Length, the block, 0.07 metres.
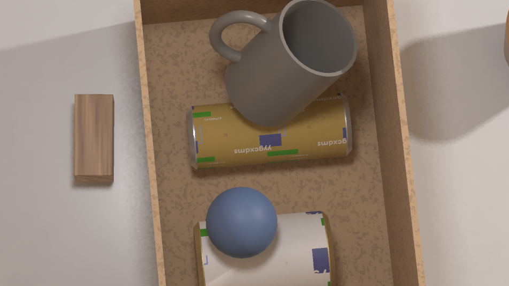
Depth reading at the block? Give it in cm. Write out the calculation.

Actual size ~ 7.0 cm (as stated)
Edge pixels: (94, 94), (94, 181)
Apparent size = 181 - 94 = 87 px
Focal length ~ 2030 px
Distance = focal length * actual size / apparent size = 2030 * 7.0 / 87 = 163.3 cm
